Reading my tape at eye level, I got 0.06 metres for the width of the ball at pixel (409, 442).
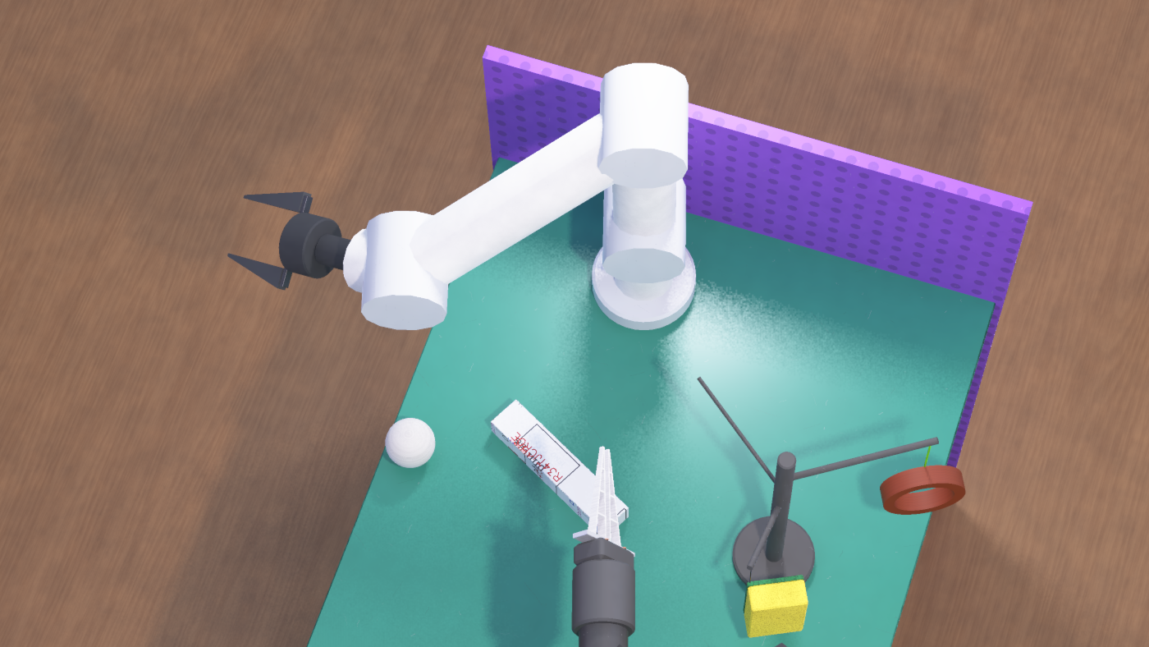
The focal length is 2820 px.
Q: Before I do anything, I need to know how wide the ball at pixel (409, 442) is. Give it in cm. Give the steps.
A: Real size = 6.0 cm (given)
Answer: 6.0 cm
